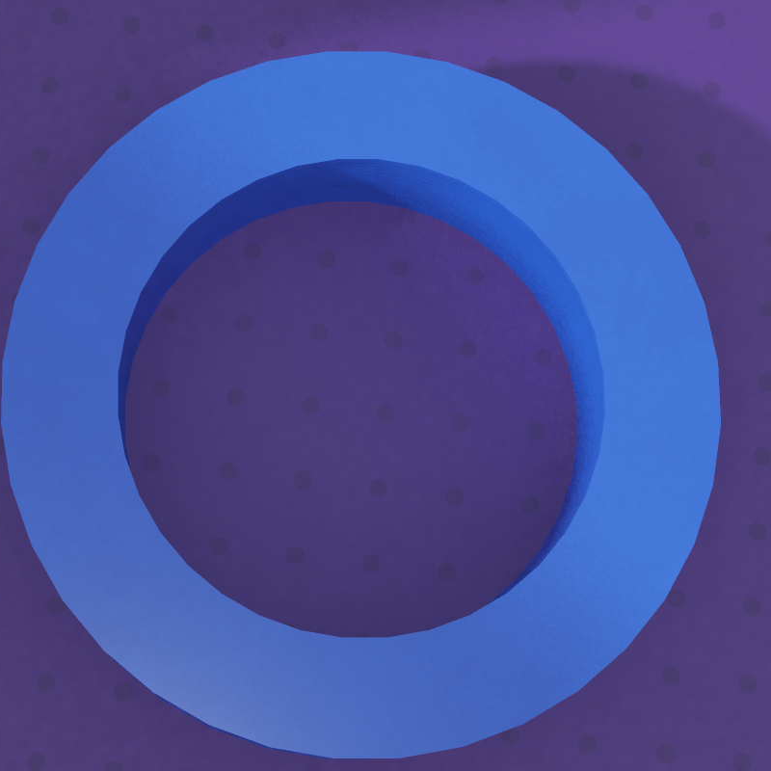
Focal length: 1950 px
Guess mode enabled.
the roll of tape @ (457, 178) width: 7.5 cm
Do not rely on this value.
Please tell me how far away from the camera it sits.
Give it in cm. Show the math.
Actual size: about 11.1 cm
Edges: (2, 405), (719, 405)
Apparent size = 719 - 2 = 717 px
Distance = focal length * actual size / apparent size = 1950 * 11.1 / 717 = 30.2 cm
